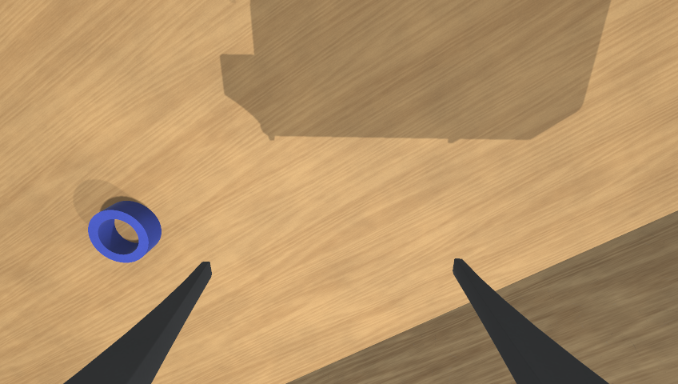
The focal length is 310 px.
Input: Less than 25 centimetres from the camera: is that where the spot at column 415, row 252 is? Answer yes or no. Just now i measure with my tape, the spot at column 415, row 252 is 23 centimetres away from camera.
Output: Yes
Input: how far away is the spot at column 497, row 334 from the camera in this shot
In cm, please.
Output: Roughly 8.6 centimetres
